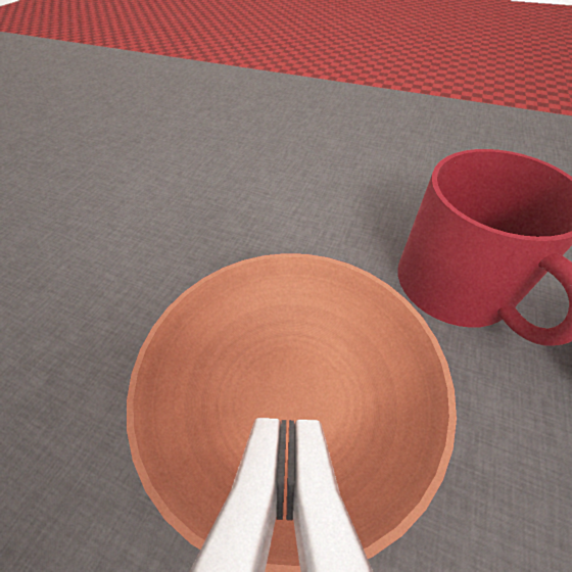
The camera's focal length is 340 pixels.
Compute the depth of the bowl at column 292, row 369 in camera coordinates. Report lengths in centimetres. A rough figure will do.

Approx. 21cm

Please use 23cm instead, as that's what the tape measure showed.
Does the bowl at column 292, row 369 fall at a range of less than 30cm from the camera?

Yes

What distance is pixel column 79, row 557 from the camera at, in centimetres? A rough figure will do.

Approx. 17cm

